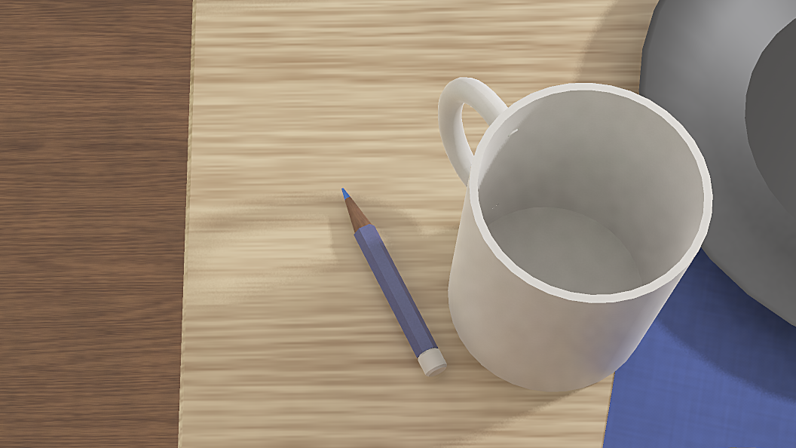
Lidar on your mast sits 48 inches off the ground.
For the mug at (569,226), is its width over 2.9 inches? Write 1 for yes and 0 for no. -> 1
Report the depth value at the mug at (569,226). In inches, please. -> Close to 22.6 inches.
